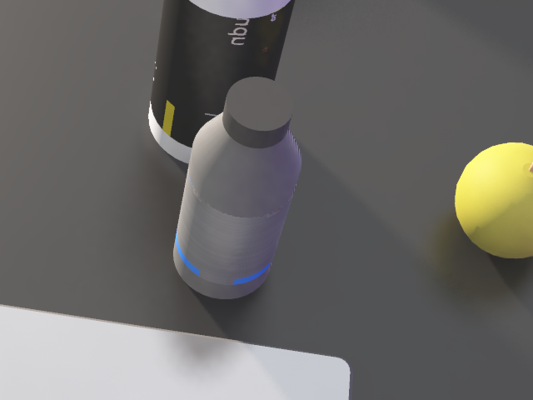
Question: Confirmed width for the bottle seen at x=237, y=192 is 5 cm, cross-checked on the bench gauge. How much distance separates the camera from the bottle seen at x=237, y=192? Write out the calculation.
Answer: True span: about 5.0 cm (given)
Edges: (187, 177), (291, 198)
Apparent span = sqrt((291 - 187)^2 + (198 - 177)^2) = 106 px
Focal length: about 1280 px
Depth = focal length * true span / apparent span = 1280 * 5.0 / 106 = 60.4 cm
